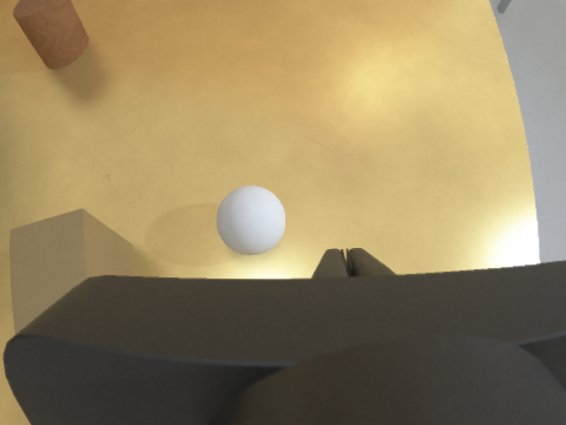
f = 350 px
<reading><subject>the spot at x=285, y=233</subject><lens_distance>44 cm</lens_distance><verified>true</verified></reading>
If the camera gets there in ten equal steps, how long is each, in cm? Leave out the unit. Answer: 4.4
